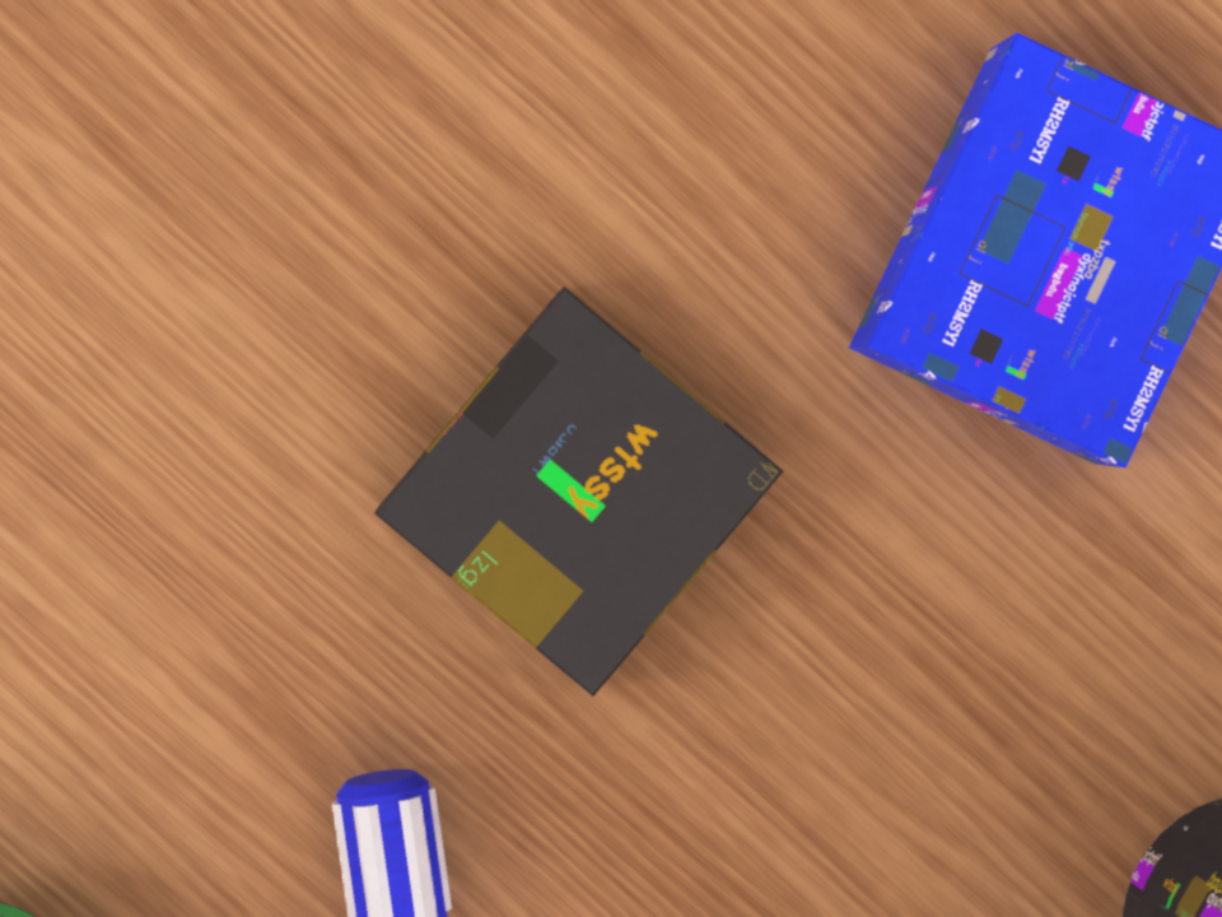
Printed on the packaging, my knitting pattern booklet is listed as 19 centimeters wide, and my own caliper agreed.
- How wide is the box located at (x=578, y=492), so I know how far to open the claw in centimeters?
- My estimate is 7.6 cm.
